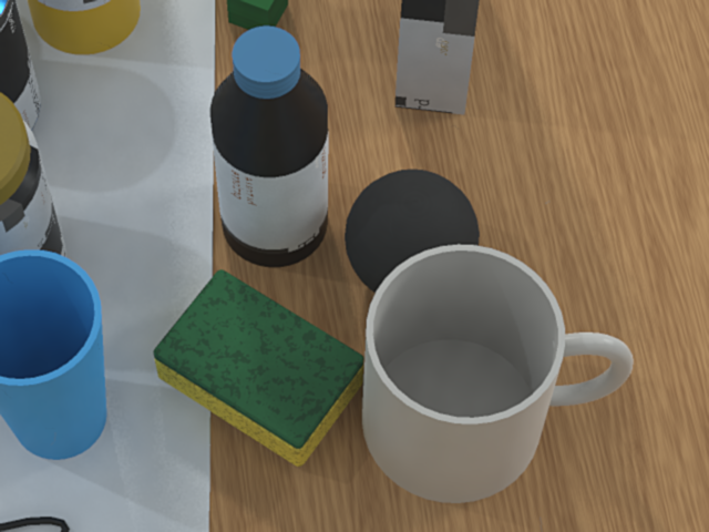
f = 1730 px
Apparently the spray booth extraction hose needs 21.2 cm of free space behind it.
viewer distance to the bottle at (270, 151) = 78.9 cm
